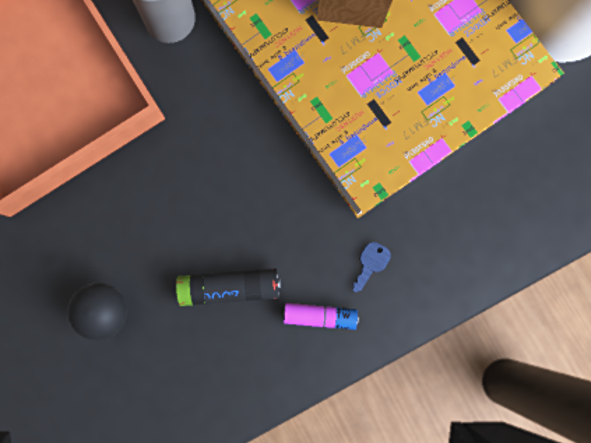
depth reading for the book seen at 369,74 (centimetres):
39.4
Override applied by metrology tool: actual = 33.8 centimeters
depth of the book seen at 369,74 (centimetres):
33.8
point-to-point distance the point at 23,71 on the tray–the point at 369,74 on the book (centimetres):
21.7
